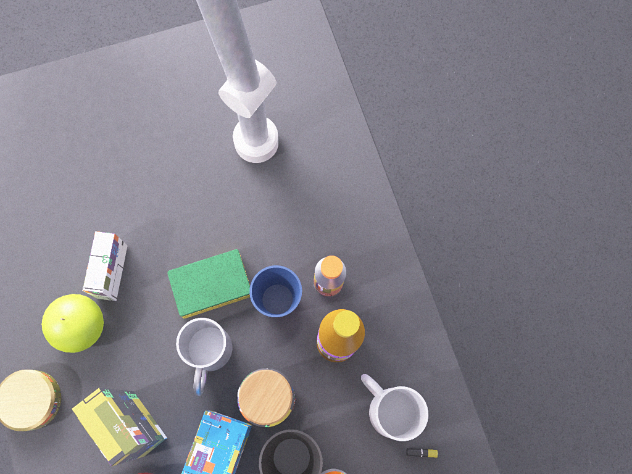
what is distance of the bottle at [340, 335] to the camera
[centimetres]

78

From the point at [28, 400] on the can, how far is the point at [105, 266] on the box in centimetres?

21.6

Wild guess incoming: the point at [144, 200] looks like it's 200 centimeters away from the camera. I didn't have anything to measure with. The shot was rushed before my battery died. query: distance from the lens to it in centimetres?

104.6

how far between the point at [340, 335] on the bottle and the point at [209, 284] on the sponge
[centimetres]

28.2

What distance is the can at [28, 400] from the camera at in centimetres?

93.2

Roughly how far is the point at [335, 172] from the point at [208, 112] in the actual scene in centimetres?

23.3

